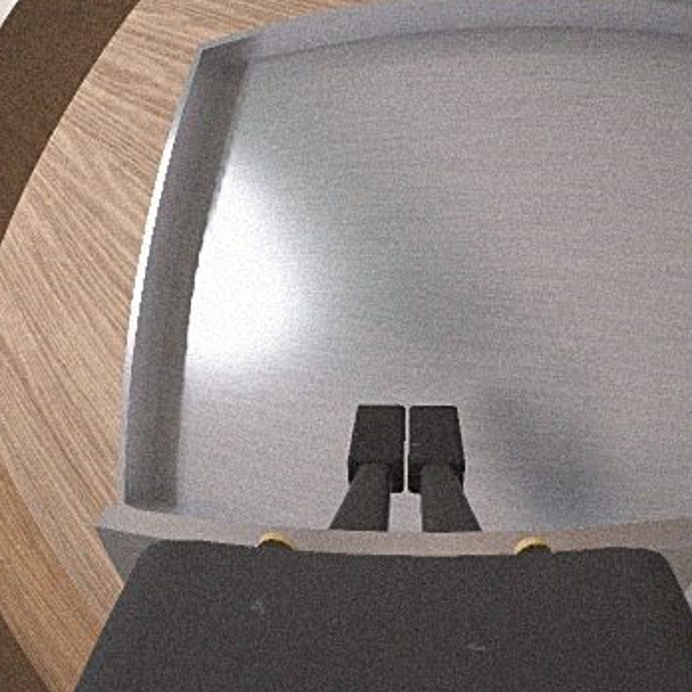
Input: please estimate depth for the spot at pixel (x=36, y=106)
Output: 1.944 m.
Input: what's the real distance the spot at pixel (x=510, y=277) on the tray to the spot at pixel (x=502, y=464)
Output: 0.071 m.
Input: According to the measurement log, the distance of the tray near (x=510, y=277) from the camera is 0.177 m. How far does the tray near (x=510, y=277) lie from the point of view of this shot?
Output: 0.177 m.
